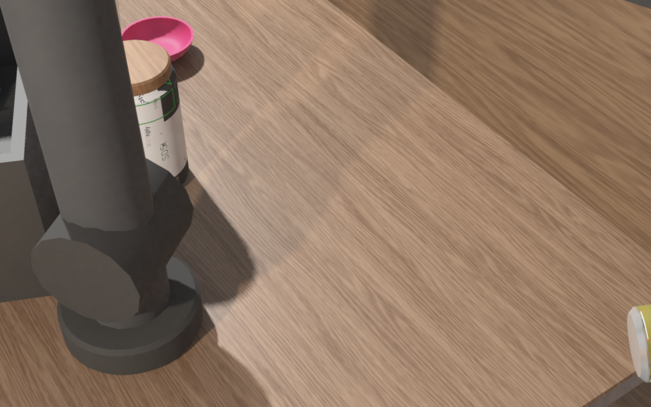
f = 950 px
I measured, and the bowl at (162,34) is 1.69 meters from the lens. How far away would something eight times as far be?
Going by the figure you gave, it's 13.52 meters.

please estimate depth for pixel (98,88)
0.93 meters.

